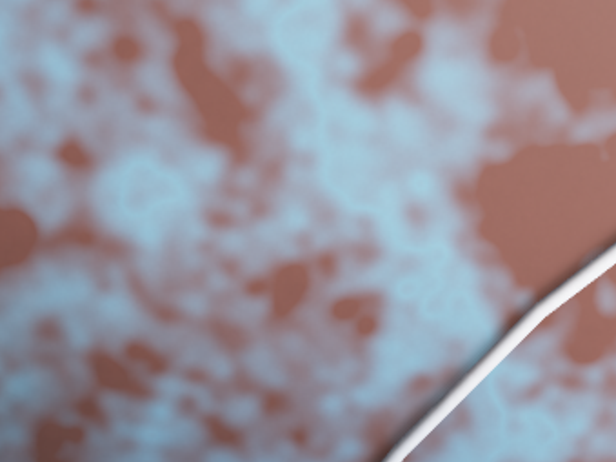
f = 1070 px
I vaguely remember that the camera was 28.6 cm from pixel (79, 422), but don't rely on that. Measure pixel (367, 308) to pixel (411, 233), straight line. Somewhere around 1.7 cm.
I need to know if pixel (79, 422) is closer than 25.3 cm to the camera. Yes.
